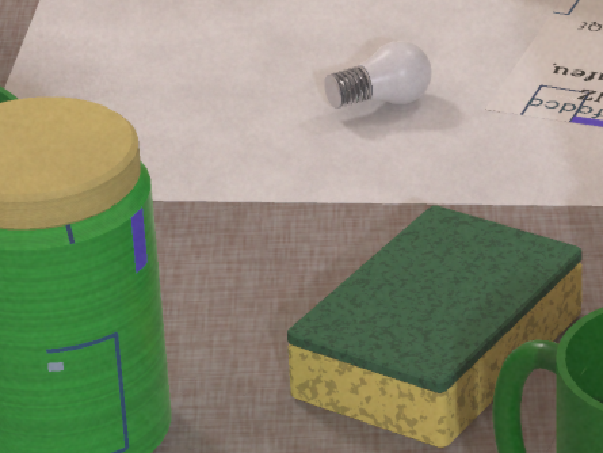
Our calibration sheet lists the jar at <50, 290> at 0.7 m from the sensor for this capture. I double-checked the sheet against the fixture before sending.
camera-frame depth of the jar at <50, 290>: 0.7 m
